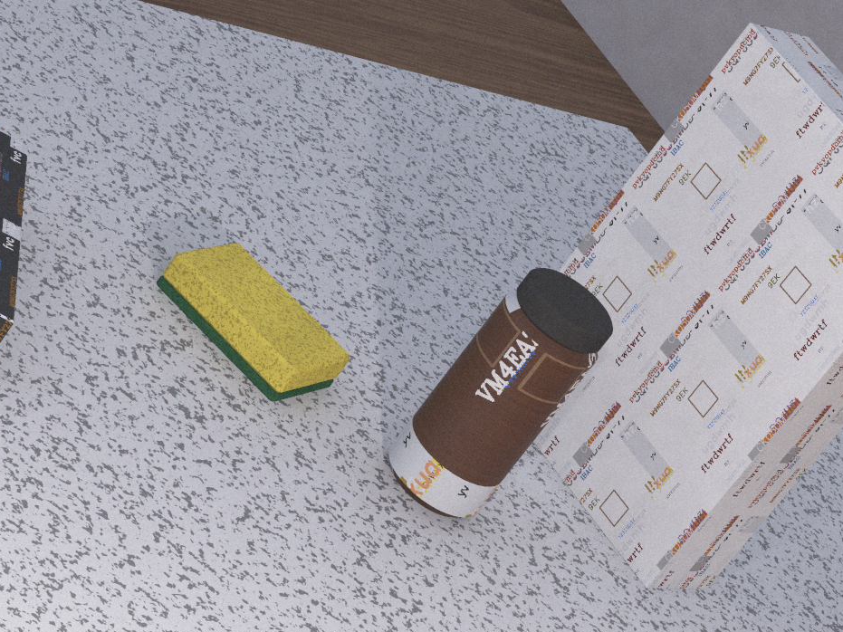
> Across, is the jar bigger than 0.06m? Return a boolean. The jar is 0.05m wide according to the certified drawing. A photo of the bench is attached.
false
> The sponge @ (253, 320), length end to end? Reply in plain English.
It's 0.09m long.
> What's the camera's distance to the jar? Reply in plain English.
The depth is 1.43m.
